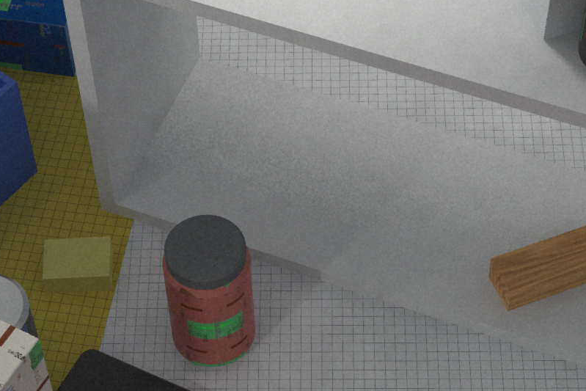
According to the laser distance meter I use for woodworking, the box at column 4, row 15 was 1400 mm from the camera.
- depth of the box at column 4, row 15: 1400 mm
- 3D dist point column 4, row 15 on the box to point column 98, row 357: 312 mm
